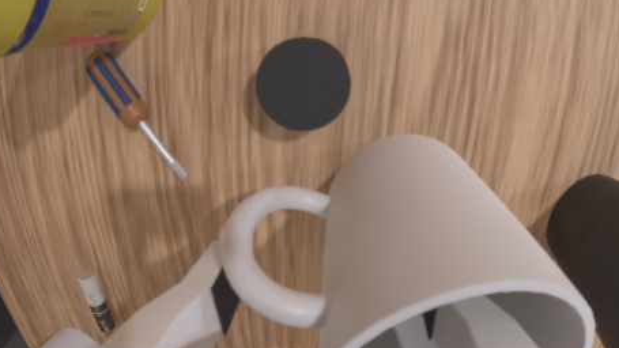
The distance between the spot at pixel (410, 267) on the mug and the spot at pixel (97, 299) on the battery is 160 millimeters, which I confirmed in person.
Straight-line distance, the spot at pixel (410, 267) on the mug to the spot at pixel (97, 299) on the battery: 160 millimeters.
